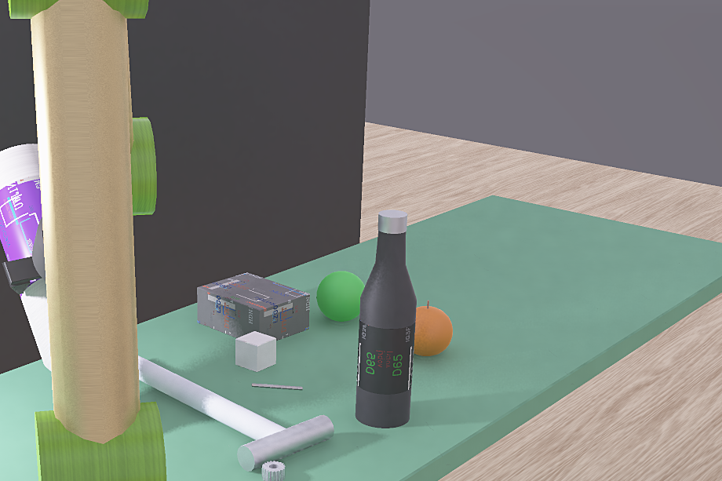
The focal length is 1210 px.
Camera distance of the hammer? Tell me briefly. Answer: The camera is 127.3cm from the hammer.
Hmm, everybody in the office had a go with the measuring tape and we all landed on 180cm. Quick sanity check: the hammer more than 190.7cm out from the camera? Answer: no
